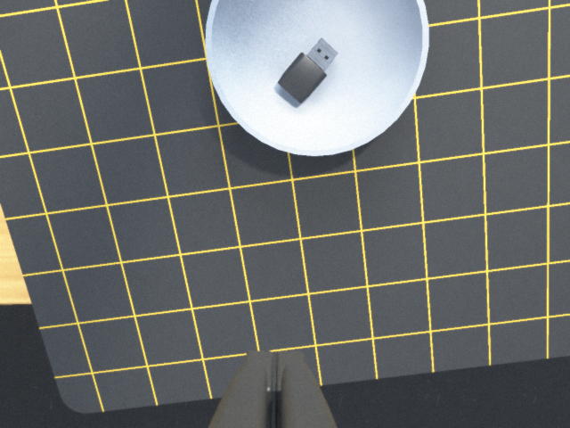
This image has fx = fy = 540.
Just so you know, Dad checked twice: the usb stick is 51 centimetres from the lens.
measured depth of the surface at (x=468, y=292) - 34 centimetres
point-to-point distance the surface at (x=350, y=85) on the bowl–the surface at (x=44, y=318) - 24 centimetres
